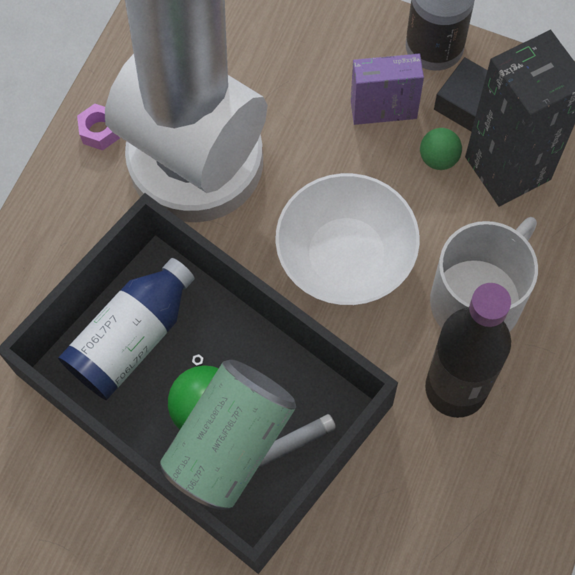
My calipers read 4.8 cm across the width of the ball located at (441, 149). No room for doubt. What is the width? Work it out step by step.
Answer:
Actual span ≈ 4.8 cm (given)
So the width is 4.8 cm.
